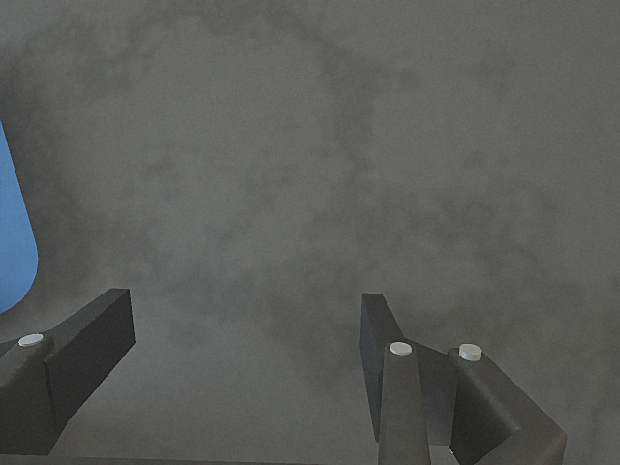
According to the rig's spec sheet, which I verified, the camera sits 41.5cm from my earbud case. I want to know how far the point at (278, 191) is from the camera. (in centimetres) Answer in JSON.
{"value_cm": 15.3}

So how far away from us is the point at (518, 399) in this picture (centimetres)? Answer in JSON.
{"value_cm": 7.7}

